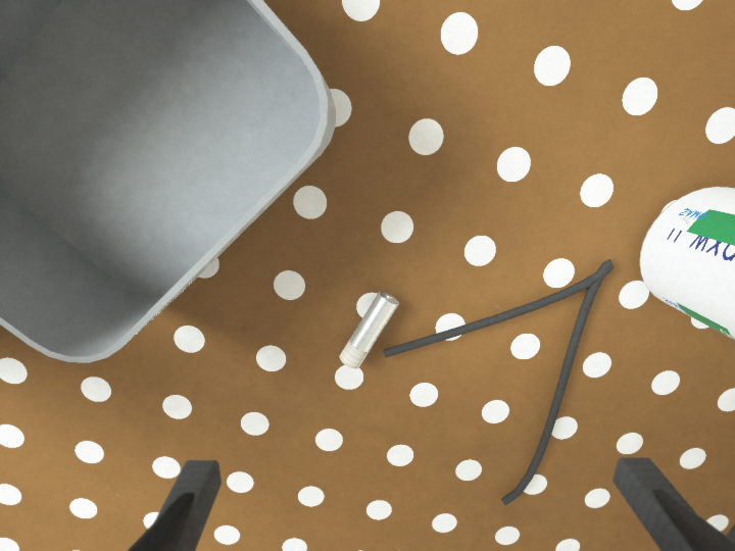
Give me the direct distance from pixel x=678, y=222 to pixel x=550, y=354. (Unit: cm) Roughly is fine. It's about 11 cm.
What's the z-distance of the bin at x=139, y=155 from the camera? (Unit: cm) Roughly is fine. That's 23 cm.
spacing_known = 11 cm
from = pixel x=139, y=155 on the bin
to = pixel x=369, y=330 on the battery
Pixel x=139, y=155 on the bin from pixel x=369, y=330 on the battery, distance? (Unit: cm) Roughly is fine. It comes to 11 cm.
